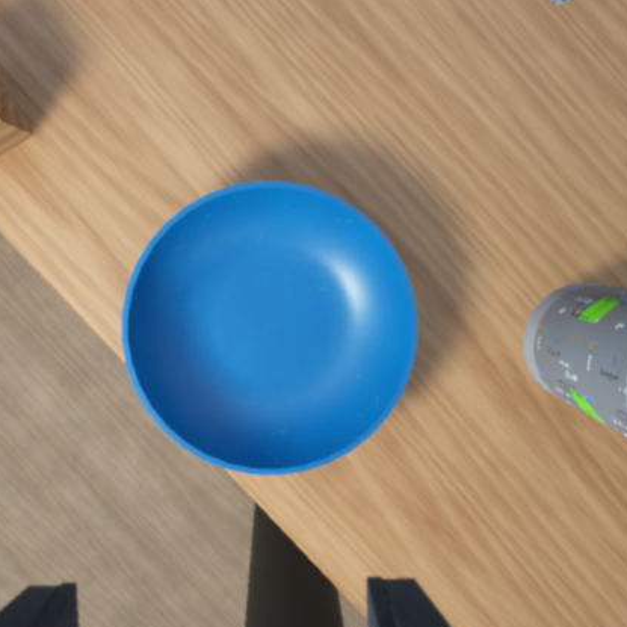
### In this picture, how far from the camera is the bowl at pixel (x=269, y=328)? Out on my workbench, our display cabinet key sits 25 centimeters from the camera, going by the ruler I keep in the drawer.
~36.4 centimeters

